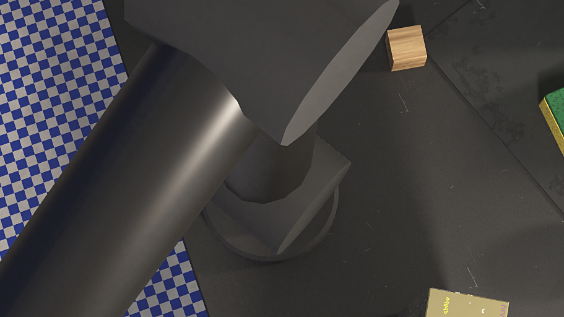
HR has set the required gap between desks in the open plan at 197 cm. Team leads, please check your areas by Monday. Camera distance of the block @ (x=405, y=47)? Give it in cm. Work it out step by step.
Real size ≈ 3.6 cm
Endpoints: (387, 51), (424, 44)
Size in the image = √((424 − 387)² + (51 − 44)²) = 38 px
Focal length ≈ 1160 px
Depth = focal length × real size ÷ size in the image = 1160 × 3.6 ÷ 38 = 109.9 cm
